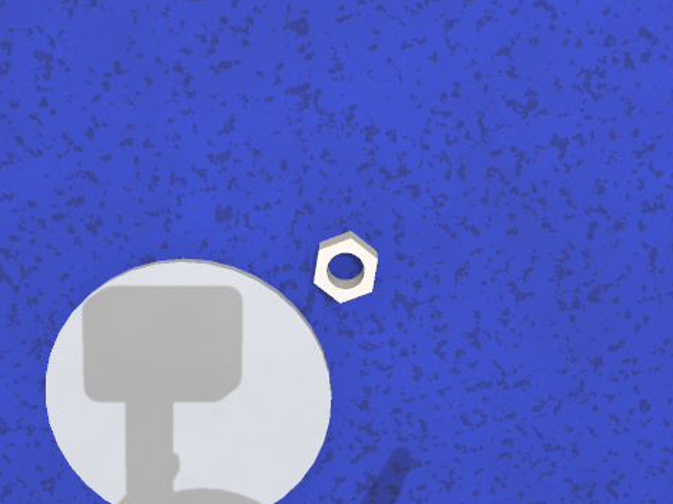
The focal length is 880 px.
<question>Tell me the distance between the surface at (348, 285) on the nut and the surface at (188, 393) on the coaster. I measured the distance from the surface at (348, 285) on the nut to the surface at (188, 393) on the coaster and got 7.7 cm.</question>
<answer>Straight-line distance, the surface at (348, 285) on the nut to the surface at (188, 393) on the coaster: 7.7 cm.</answer>
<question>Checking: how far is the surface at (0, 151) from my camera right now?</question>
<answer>The distance from the camera to the surface at (0, 151) is 32.9 cm.</answer>
